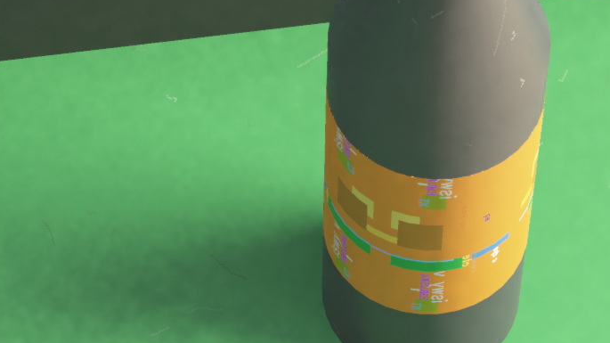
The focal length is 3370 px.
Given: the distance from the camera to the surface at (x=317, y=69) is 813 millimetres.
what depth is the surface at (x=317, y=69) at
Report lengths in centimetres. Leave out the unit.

81.3

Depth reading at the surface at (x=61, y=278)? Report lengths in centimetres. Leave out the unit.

78.3

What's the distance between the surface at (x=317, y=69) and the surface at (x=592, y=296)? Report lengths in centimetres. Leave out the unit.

8.9

